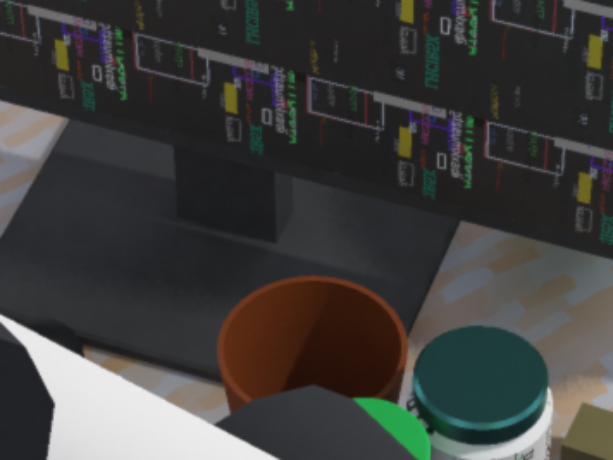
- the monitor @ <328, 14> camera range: 146.5 cm
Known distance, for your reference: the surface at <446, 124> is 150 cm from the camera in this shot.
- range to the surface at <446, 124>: 150 cm
